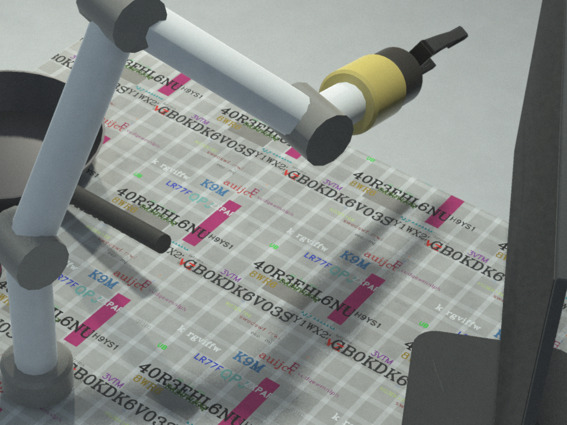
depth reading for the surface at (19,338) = 1.48 meters
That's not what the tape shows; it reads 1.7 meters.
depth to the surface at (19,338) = 1.7 meters
